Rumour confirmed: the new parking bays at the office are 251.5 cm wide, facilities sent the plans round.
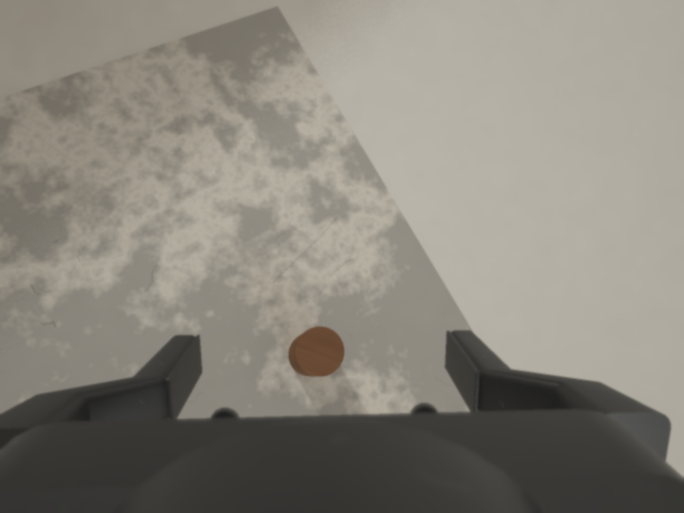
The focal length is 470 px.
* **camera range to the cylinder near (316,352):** 20.9 cm
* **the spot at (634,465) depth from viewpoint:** 6.1 cm
